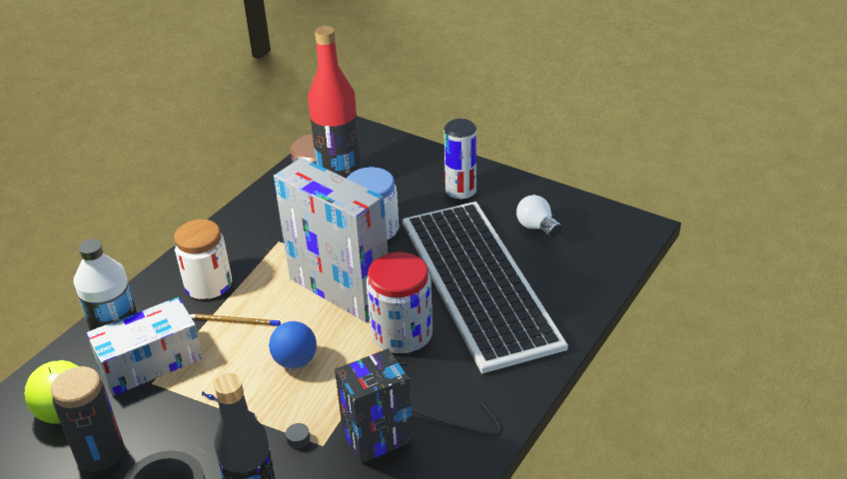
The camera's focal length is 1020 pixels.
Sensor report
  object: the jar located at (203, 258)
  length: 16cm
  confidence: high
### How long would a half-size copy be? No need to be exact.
8cm

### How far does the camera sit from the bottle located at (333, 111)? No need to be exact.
217cm

